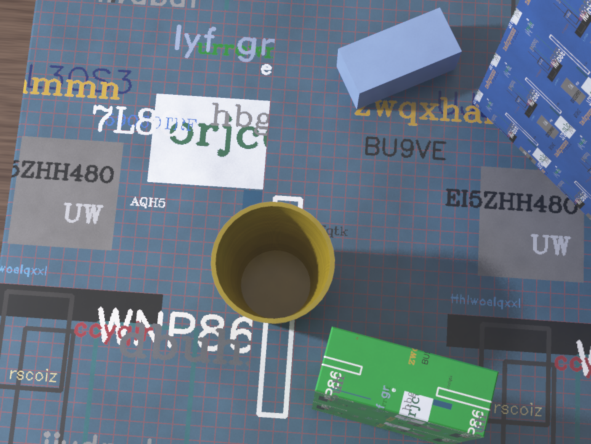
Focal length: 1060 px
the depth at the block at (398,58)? Around 76.7 cm.
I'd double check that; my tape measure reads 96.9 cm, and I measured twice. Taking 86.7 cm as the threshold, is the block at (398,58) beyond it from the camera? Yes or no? yes
